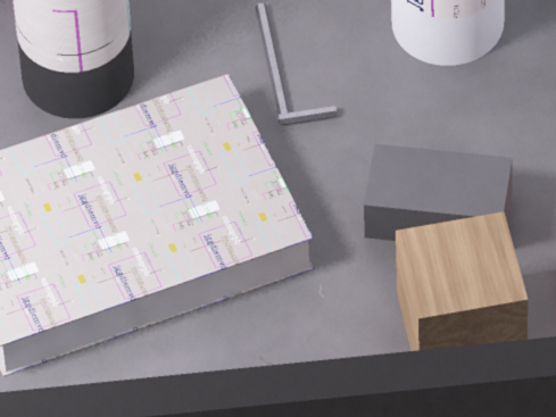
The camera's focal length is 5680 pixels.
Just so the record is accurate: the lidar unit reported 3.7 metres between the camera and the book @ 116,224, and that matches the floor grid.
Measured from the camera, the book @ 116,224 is 3.7 metres away.
